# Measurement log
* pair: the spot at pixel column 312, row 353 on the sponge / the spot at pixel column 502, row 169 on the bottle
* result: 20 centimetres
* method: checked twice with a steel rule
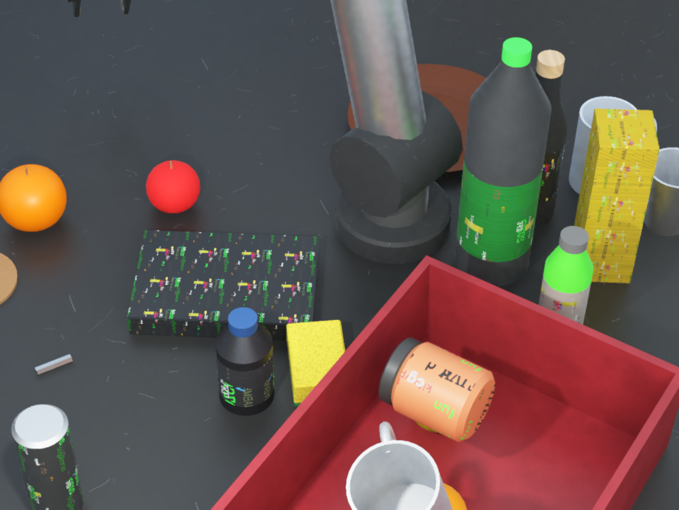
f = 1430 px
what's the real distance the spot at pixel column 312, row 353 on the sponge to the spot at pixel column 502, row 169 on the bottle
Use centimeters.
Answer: 20 centimetres
